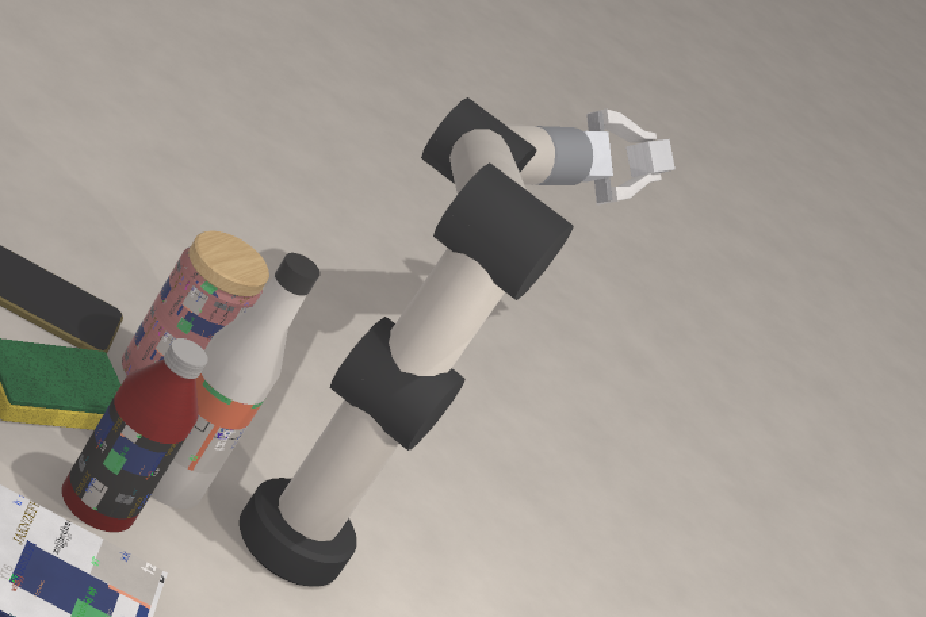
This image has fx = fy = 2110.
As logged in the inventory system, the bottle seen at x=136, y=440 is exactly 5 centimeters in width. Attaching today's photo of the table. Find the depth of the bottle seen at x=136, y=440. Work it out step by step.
Physical size ≈ 5.0 cm (given)
Edge pixels: (106, 412), (175, 454)
Size in the image = √((175 - 106)² + (454 - 412)²) = 81 px
Distance from the camera = focal length × physical size / size in the image = 2110 × 5.0 / 81 = 130.2 cm
